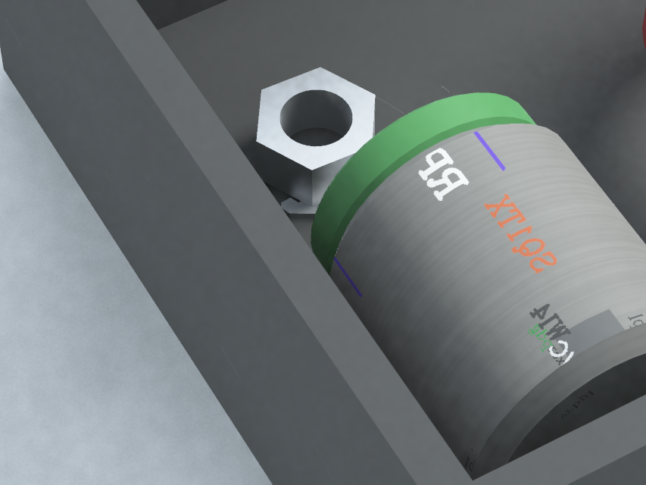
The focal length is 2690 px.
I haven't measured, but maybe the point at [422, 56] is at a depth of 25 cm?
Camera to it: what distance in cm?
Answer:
95 cm.
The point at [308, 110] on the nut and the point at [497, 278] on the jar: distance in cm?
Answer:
15 cm.
